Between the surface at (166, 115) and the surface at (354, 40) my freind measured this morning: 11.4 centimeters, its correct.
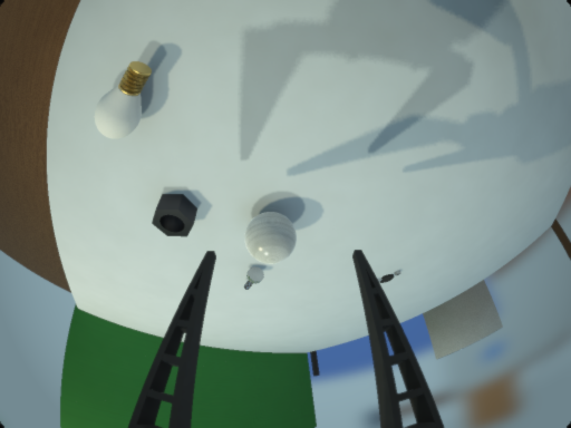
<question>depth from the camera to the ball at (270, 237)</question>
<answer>15 centimeters</answer>
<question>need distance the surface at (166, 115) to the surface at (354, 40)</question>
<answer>11.4 centimeters</answer>
